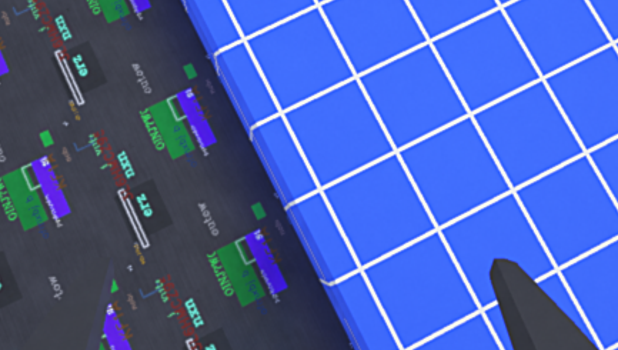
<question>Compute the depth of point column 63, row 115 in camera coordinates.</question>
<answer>85.7 cm.</answer>
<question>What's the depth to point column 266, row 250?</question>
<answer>86.3 cm.</answer>
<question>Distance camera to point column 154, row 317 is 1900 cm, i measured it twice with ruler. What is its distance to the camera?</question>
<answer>I think there's been a mix-up: it looks like 84.1 cm, not 1900 cm.</answer>
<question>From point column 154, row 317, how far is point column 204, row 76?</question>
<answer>32.9 cm.</answer>
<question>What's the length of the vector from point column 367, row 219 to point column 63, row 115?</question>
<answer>74.6 cm.</answer>
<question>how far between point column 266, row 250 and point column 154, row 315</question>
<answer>16.7 cm.</answer>
